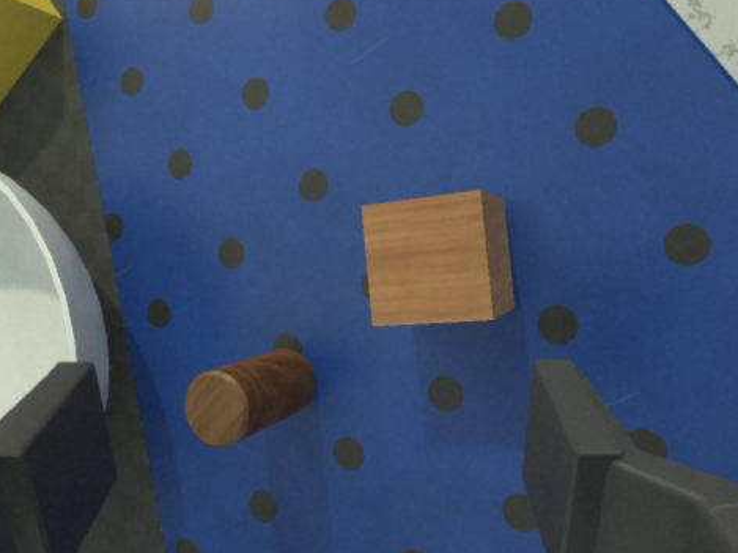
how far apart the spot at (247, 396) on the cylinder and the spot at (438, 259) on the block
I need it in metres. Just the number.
0.08

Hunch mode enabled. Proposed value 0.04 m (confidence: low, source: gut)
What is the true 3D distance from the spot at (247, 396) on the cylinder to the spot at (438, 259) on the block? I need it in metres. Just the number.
0.08

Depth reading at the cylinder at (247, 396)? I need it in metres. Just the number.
0.211

